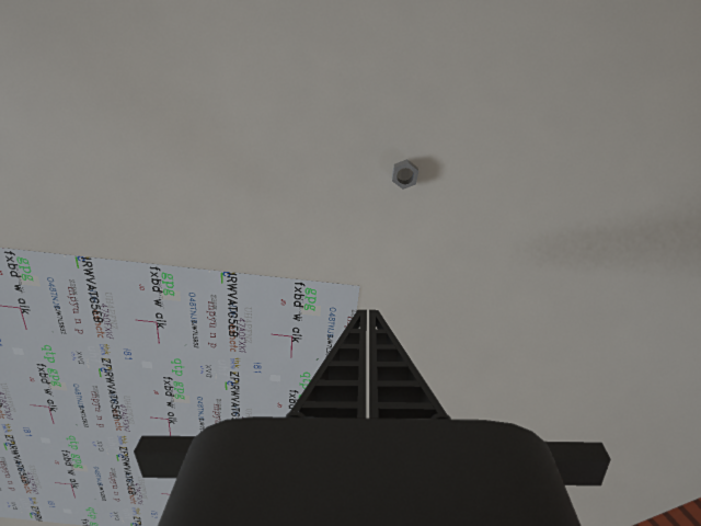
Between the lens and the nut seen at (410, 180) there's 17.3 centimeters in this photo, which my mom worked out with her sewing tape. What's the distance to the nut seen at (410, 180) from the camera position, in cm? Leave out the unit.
17.3

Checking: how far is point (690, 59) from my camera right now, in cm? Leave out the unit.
15.2

